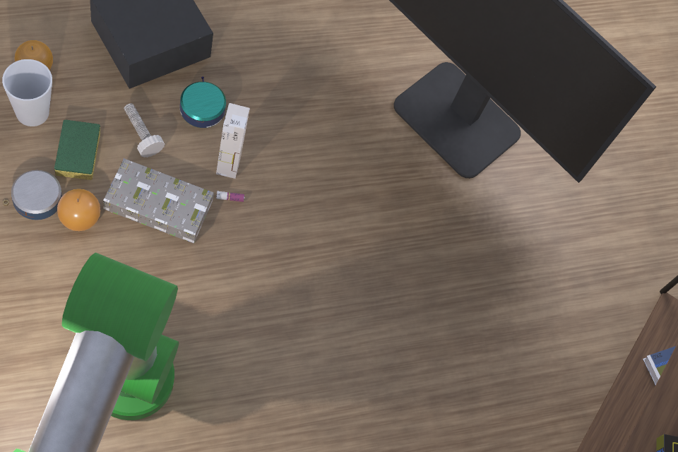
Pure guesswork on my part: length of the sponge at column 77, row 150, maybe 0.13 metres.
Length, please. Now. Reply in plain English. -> It's about 0.11 metres long.
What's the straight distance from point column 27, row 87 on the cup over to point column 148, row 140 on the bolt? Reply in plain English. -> Just about 0.24 metres.
